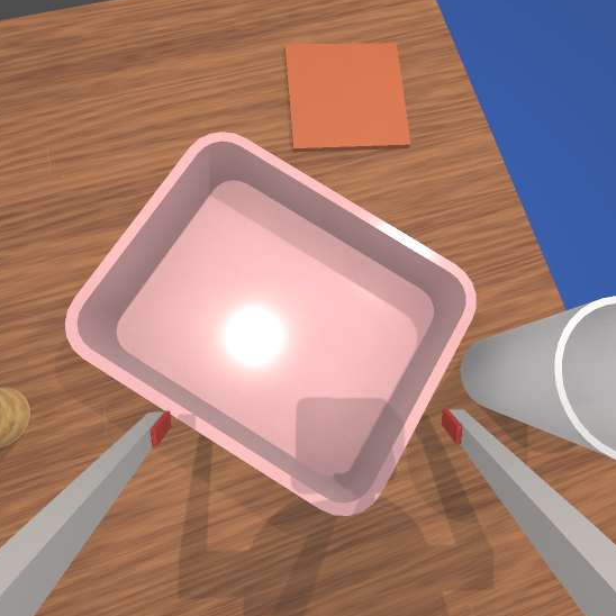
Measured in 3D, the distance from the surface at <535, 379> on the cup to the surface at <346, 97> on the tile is 22.2 centimeters.
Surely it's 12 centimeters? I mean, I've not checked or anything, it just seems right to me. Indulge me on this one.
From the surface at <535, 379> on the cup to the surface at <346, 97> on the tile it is 22.2 centimeters.
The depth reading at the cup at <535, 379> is 15 centimeters.
